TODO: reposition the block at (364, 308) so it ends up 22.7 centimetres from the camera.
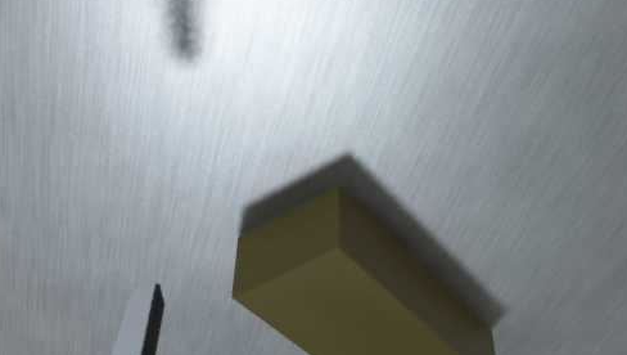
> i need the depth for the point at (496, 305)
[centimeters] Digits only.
21.9
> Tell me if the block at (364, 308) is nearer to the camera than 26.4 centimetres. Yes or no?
Yes.
